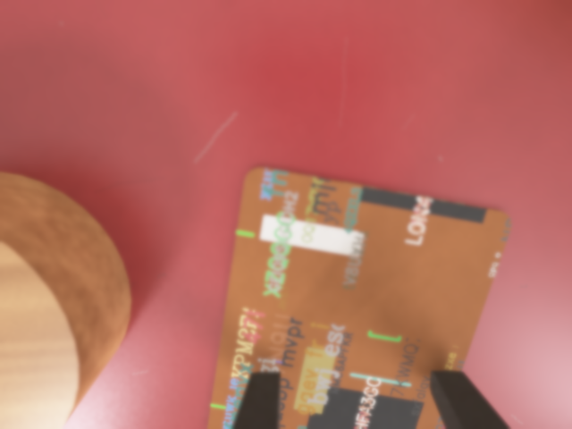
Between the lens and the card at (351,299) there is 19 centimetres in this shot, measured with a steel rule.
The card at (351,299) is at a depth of 19 centimetres.
